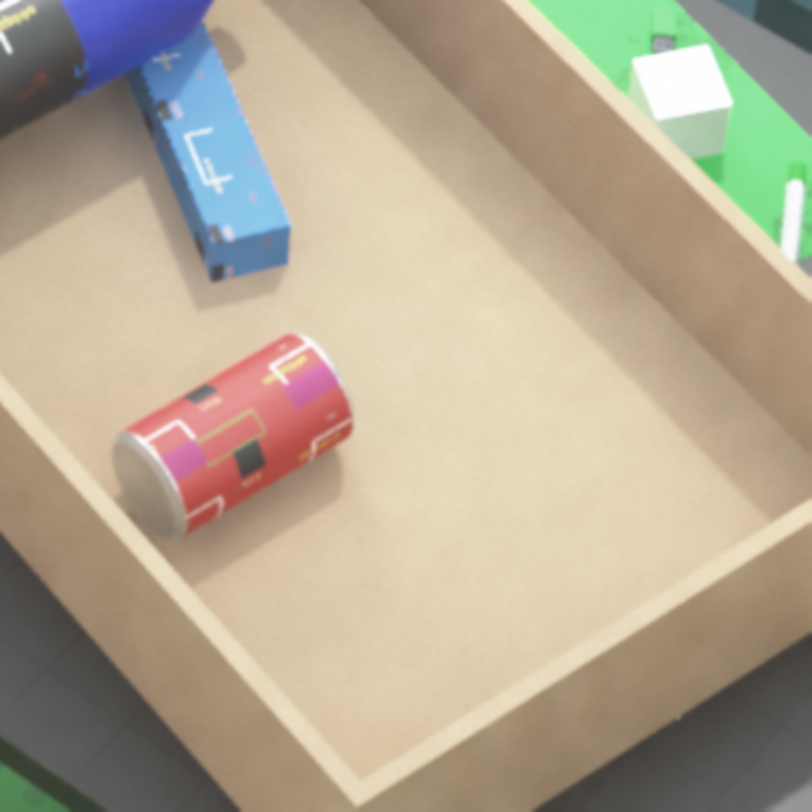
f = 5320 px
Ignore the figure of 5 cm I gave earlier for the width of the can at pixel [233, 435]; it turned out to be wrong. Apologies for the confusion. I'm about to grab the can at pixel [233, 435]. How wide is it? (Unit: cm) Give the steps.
Depth ≈ 286.7 cm
Endpoints: (202, 383), (264, 487)
Apparent span = √((264 - 202)² + (487 - 383)²) = 121 px
Actual span = depth × apparent span / focal length = 286.7 × 121 / 5320 = 6.5 cm
